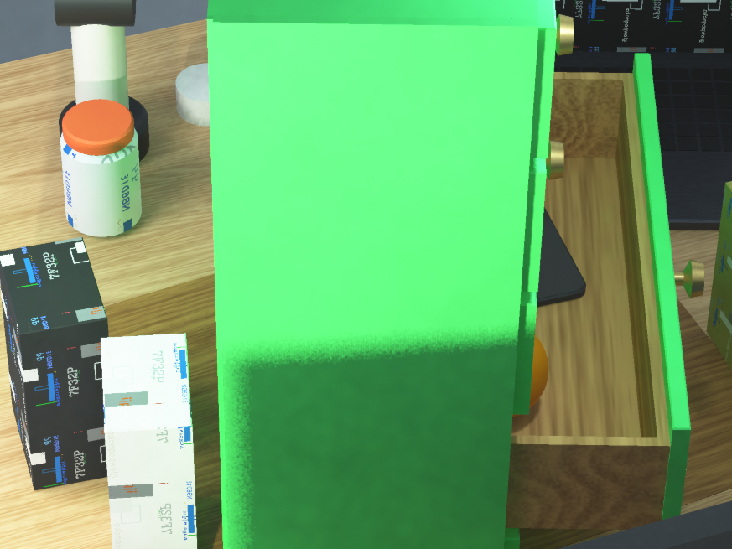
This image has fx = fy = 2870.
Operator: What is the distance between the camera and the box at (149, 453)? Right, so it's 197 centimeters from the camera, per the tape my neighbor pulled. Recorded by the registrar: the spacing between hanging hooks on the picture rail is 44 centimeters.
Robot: 197 centimeters
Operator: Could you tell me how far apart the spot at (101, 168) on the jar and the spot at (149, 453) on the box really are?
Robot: 39 centimeters
